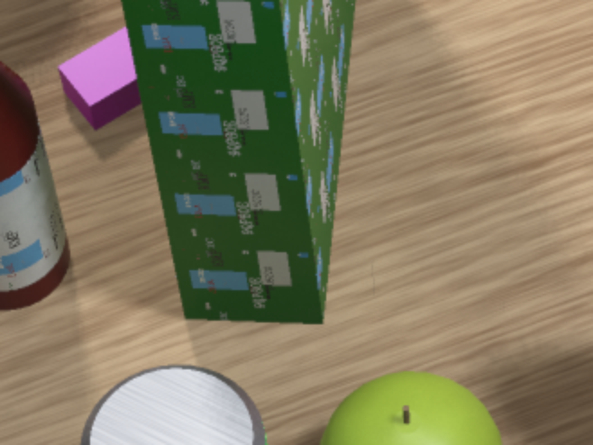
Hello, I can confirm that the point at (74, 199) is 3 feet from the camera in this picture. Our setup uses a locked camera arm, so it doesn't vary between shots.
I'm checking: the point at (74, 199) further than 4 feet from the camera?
No
